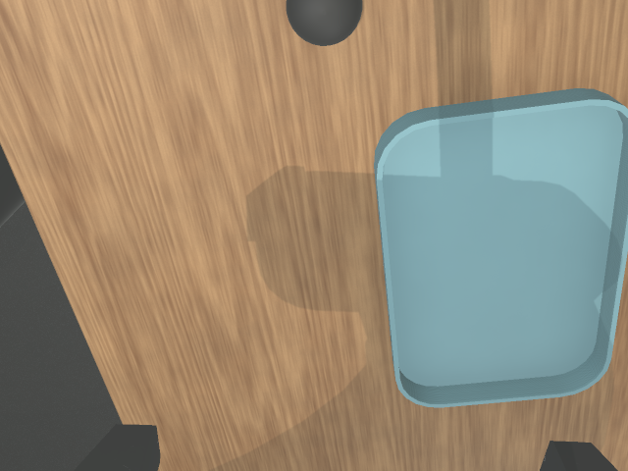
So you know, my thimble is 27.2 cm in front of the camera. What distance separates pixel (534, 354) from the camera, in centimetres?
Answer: 47.9
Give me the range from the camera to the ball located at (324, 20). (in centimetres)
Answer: 31.2
